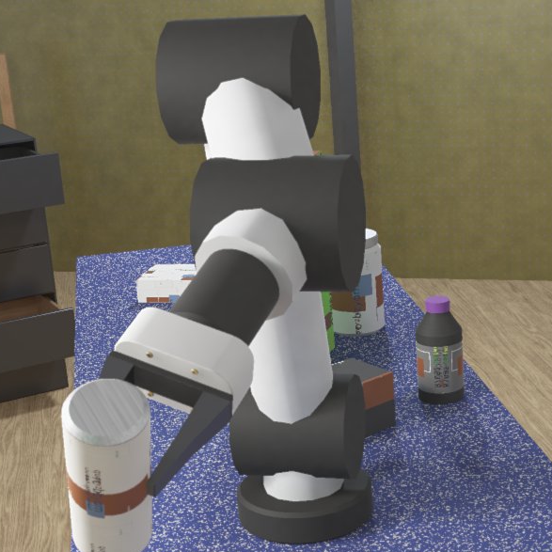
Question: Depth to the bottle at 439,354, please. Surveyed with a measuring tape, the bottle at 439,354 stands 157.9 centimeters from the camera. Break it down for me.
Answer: Distance from the camera = 157.9 cm (as stated)
So the depth is 157.9 cm.
